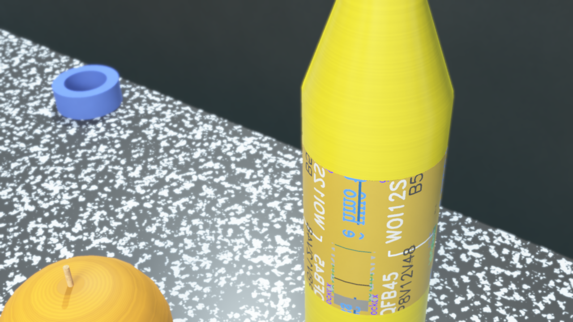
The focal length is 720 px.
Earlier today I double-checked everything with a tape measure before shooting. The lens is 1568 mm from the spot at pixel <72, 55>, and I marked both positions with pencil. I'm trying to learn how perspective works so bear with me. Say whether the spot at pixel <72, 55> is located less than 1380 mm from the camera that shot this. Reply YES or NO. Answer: NO.
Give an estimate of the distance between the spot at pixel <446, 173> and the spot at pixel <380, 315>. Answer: Approx. 699 mm.
